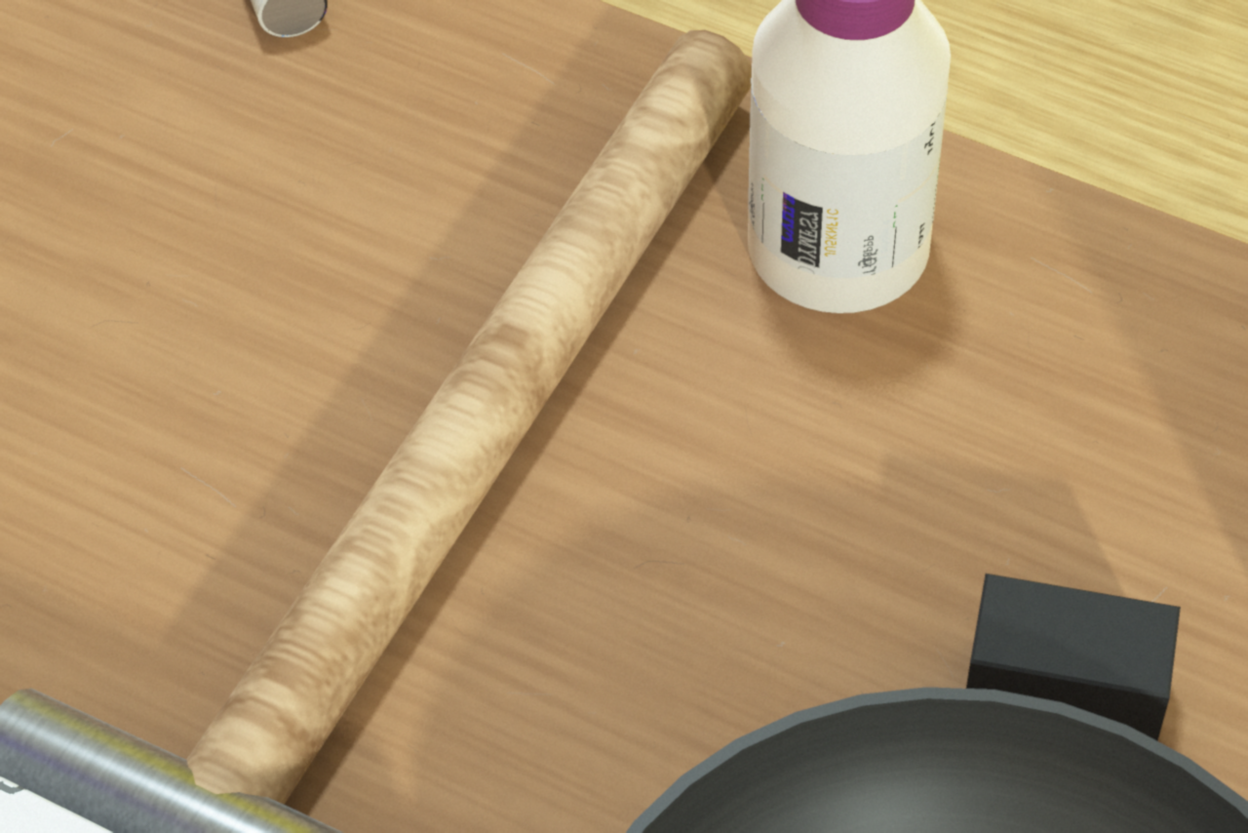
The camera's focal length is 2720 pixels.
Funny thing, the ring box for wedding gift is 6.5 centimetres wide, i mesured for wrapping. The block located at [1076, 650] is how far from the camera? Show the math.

Actual span: about 2.7 cm
Endpoints: (1065, 703), (1085, 590)
Span in the image = sqrt((1085 - 1065)^2 + (703 - 590)^2) = 115 px
Distance = focal length * actual span / span in the image = 2720 * 2.7 / 115 = 63.9 cm
